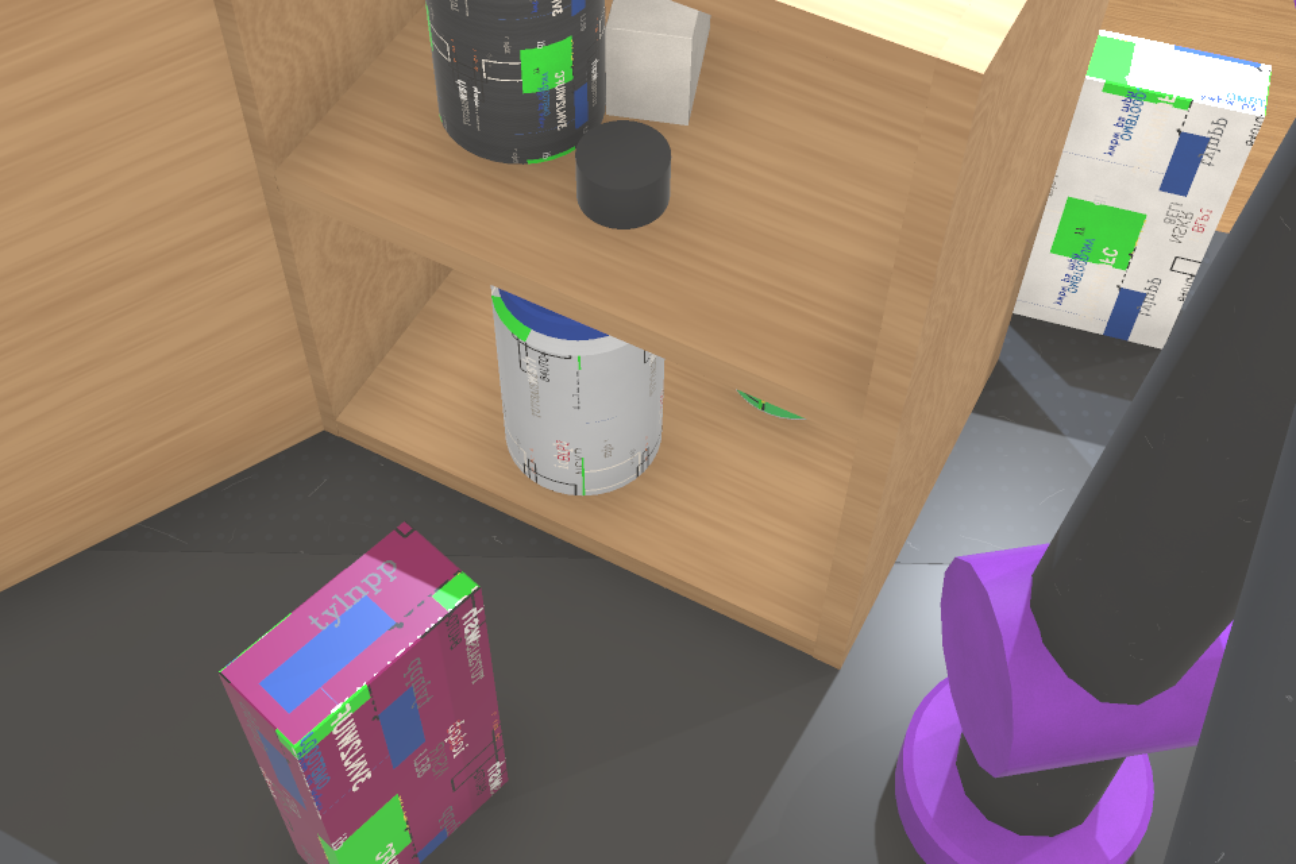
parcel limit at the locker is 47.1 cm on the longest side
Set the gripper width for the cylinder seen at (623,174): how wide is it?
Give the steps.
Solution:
Distance from the camera ~ 68.9 cm
Edge pixels: (577, 174), (670, 174)
Apparent size = 670 - 577 = 93 px
Focal length ~ 1660 px
Actual size = distance from the camera * apparent size / focal length = 68.9 * 93 / 1660 = 3.9 cm
